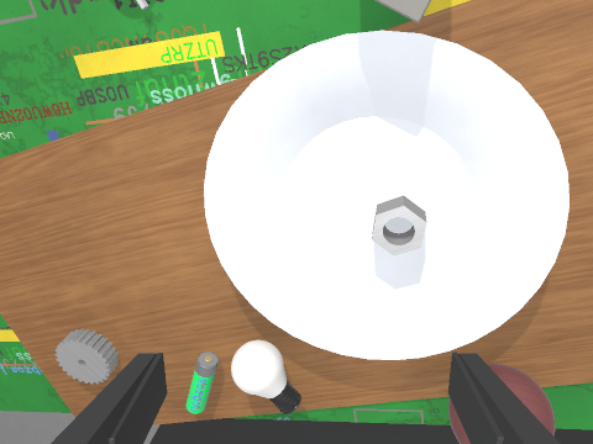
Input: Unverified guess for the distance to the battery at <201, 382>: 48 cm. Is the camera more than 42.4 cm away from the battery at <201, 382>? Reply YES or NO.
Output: NO
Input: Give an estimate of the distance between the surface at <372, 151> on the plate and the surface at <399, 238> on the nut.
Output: 4.9 cm
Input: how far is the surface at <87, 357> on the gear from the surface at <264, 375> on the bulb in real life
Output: 14.1 cm
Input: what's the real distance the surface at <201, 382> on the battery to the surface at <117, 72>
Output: 20.6 cm
